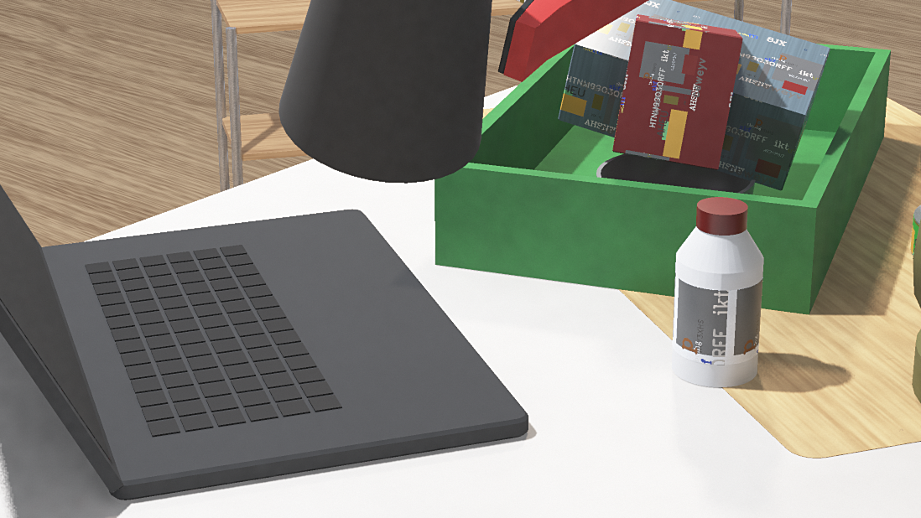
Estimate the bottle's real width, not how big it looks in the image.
around 2 in
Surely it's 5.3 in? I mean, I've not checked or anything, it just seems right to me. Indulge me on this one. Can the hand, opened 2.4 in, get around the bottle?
yes
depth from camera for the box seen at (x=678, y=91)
around 50 in
